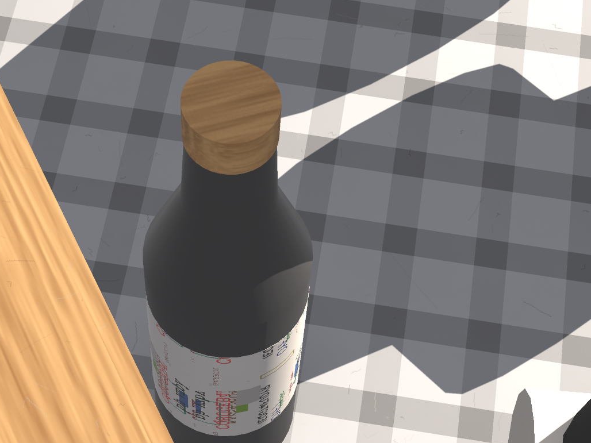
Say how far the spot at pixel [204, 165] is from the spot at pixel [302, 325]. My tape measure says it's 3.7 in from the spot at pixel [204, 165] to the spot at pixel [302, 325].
3.7 in
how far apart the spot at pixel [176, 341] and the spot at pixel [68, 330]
7.1 in
